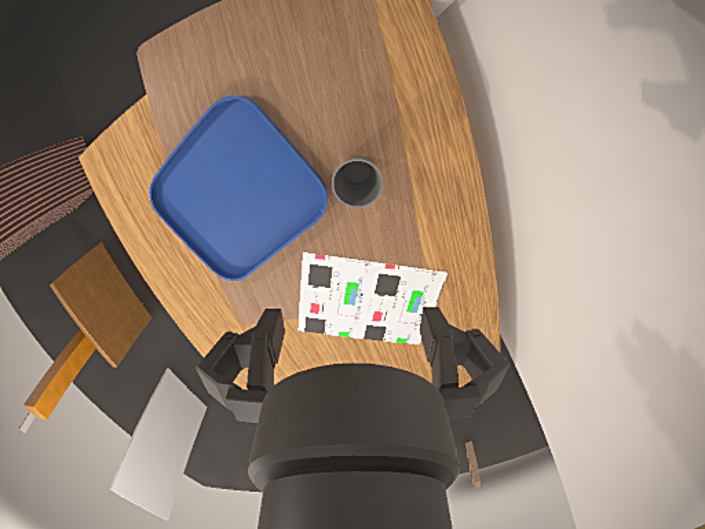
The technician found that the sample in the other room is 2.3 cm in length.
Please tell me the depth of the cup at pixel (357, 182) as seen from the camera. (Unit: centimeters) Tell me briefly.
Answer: Approximately 51.1 cm.
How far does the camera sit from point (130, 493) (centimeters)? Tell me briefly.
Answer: Roughly 131.4 cm.
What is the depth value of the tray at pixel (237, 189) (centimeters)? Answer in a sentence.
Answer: The tray at pixel (237, 189) sits about 51.9 cm away.
